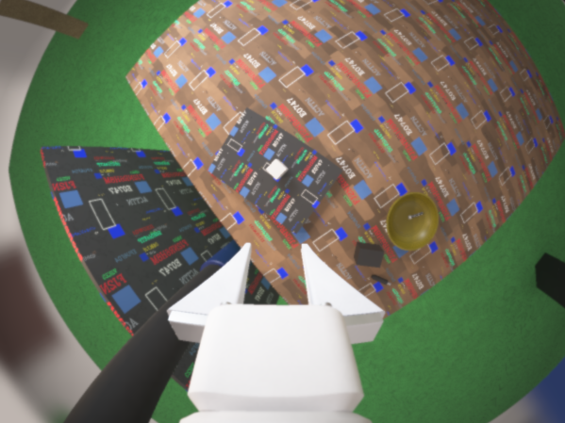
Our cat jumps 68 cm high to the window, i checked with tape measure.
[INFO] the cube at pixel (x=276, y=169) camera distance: 38.3 cm
